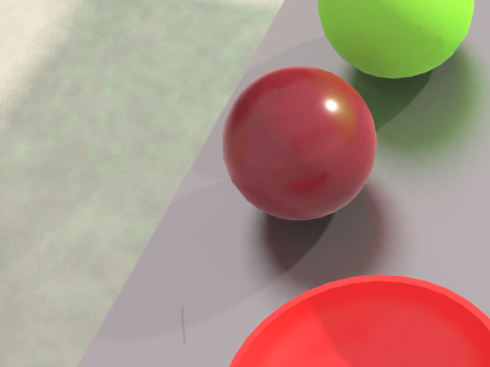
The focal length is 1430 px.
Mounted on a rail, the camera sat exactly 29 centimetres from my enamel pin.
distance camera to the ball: 58.5 centimetres
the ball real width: 6.5 centimetres
